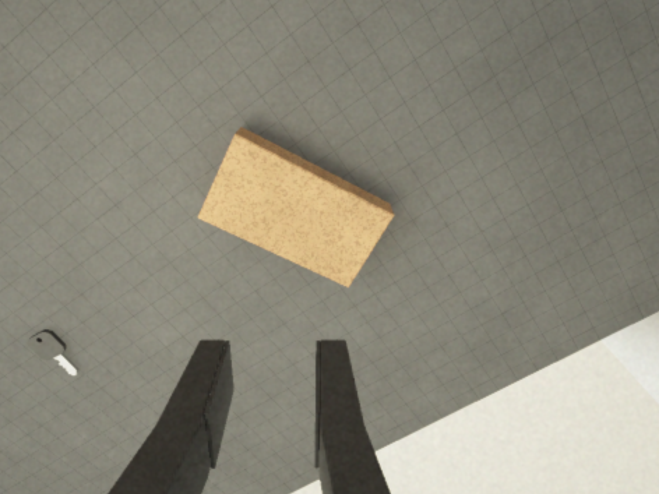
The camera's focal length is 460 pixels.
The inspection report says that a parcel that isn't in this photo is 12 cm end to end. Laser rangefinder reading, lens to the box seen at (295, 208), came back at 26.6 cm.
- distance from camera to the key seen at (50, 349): 32.7 cm
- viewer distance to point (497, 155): 27.7 cm
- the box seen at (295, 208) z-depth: 26.6 cm
